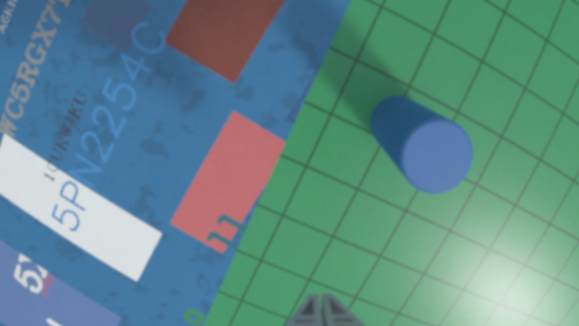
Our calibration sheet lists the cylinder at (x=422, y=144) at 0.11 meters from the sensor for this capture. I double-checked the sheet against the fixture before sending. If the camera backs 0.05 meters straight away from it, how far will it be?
0.16 meters.
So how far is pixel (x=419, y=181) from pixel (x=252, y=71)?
About 0.075 meters.
